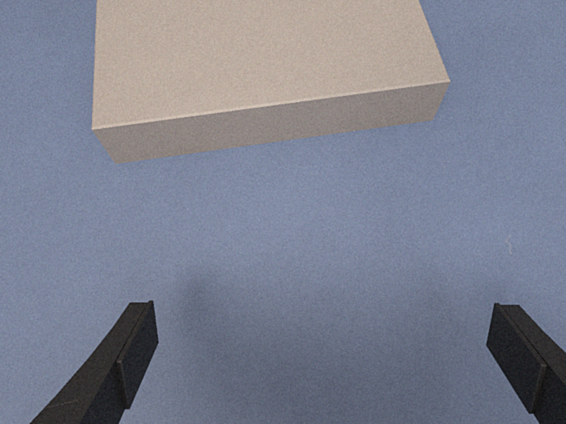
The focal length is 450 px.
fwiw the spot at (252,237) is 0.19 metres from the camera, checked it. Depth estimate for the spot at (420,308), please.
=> 0.18 metres
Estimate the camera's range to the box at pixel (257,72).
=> 0.19 metres
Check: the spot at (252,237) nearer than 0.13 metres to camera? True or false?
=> false
